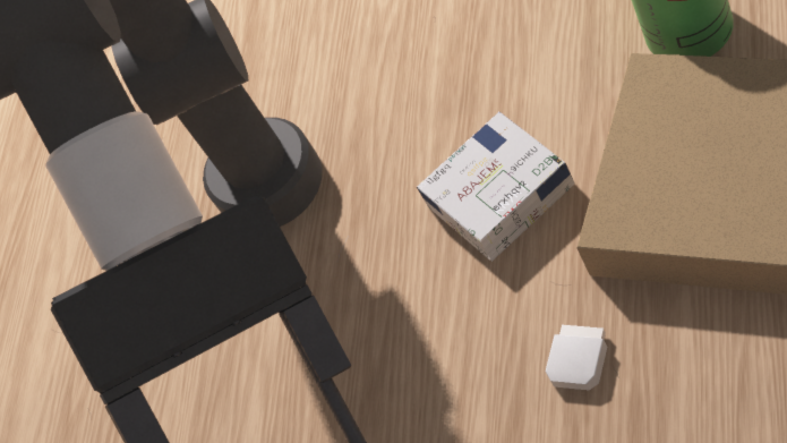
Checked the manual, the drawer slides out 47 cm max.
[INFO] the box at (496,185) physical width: 8 cm.
